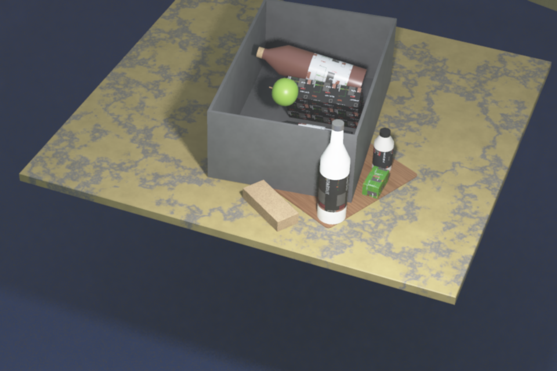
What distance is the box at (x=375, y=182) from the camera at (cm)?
Around 337 cm
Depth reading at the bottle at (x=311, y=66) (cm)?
Around 354 cm
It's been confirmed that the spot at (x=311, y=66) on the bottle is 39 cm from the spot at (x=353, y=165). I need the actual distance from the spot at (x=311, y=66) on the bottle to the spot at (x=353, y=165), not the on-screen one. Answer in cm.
39 cm
